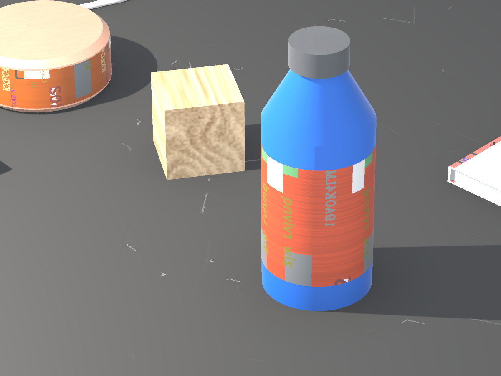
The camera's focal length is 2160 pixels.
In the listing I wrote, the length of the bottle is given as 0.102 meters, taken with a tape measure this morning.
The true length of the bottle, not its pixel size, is 0.102 meters.
